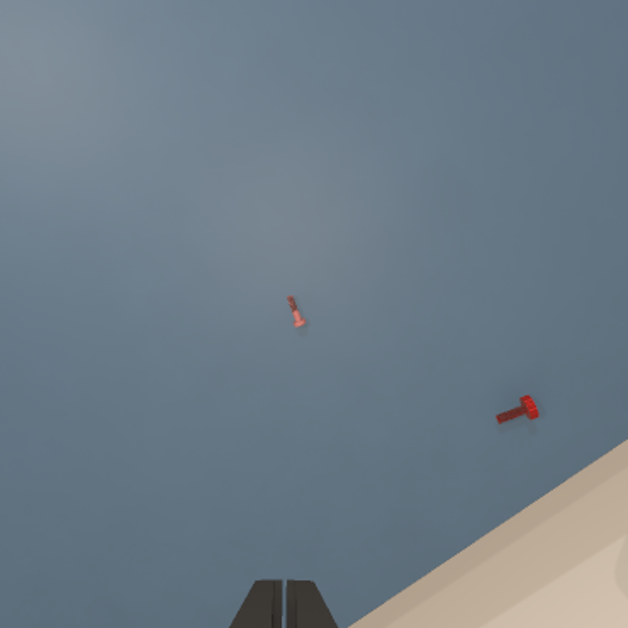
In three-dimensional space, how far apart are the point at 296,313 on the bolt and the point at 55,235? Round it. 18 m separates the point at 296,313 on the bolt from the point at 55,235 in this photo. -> I think there's been a mix-up: it looks like 18 cm, not 18 m.
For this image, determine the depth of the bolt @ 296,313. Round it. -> I'd estimate 44 cm.
